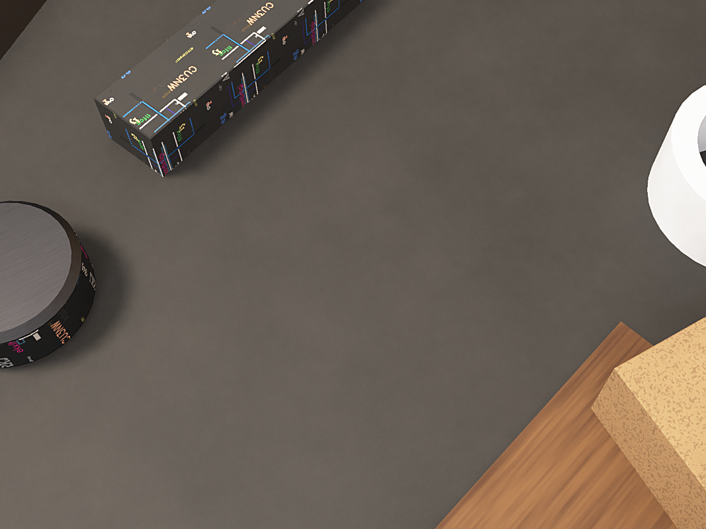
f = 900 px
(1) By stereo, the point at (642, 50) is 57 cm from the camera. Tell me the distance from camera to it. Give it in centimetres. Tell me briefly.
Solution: Depth: 57 cm.
